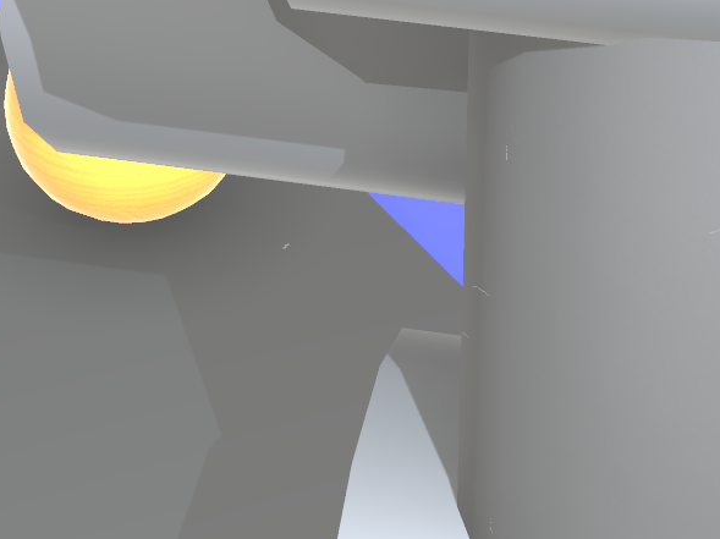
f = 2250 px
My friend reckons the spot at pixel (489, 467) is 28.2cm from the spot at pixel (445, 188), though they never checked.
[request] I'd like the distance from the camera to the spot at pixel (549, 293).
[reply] 31.3cm
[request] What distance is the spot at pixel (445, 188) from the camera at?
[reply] 42.1cm
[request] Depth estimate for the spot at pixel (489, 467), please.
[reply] 35.5cm
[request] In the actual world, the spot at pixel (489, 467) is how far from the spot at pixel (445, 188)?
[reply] 8.1cm
